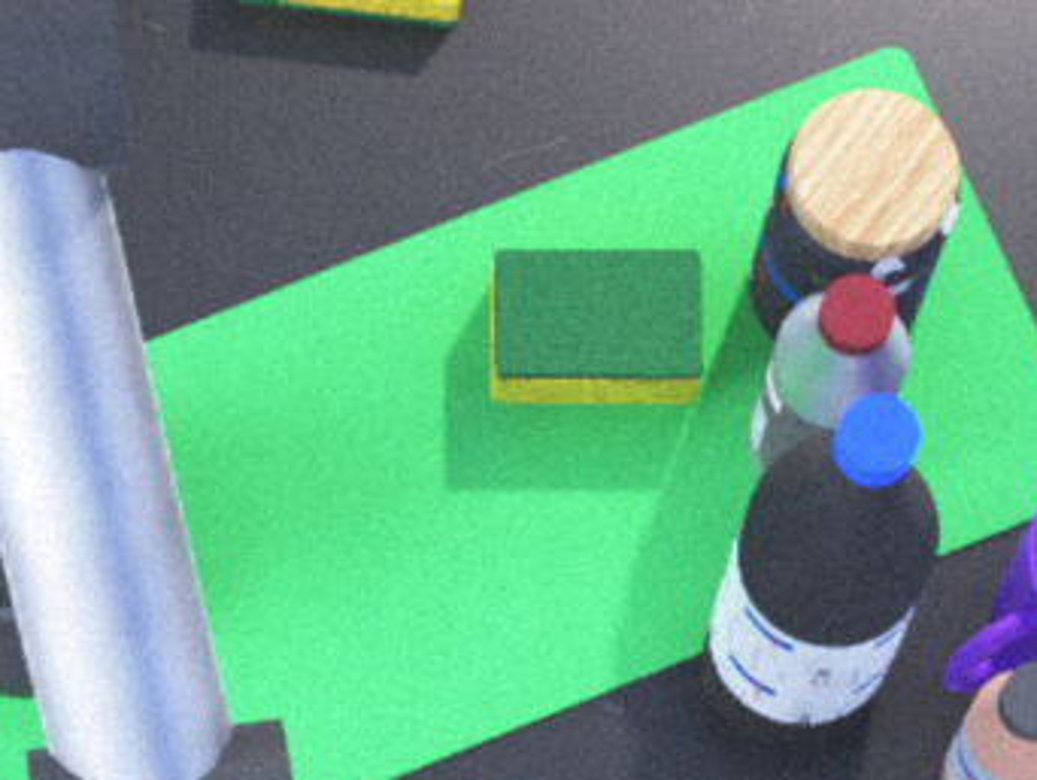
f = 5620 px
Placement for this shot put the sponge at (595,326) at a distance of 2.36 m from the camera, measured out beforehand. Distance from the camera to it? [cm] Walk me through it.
Depth ≈ 236.0 cm, as given
So the depth is 236.0 cm.
